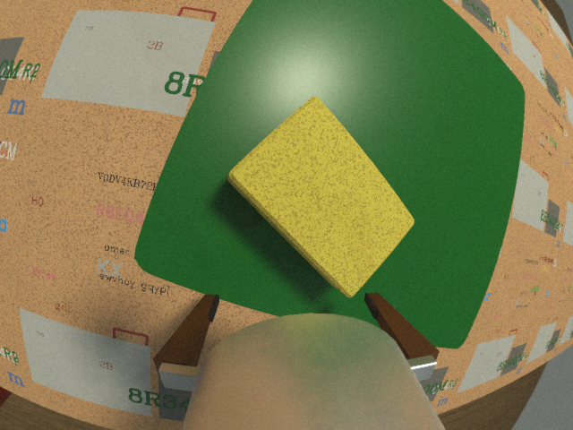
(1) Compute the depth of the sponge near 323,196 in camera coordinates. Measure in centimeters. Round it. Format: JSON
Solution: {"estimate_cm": 15}
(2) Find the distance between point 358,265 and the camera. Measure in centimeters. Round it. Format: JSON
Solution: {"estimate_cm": 16}
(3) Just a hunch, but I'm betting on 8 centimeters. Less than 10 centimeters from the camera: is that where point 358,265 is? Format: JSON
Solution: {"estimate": false}
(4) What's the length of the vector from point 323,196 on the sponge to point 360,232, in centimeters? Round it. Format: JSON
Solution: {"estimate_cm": 3}
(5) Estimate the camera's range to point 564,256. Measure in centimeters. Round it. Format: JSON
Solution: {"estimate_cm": 32}
